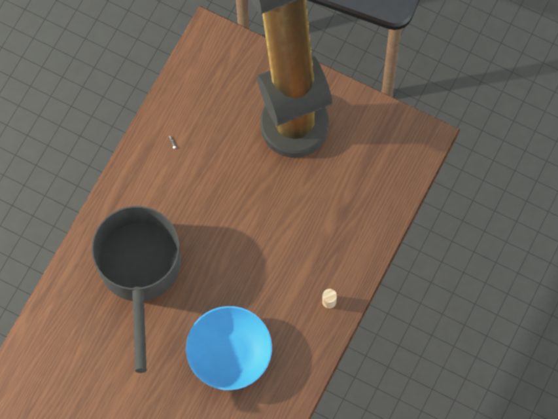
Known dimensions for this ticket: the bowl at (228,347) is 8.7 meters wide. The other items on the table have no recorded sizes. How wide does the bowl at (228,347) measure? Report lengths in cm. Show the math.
8.7 meters can't be right, so I'll go by the picture.
Distance ≈ 349.5 cm
Edge pixels: (186, 348), (271, 348)
Apparent span = 271 - 186 = 85 px
Focal length ≈ 1800 px
True span = distance * apparent span / focal length = 349.5 * 85 / 1800 = 16.5 cm
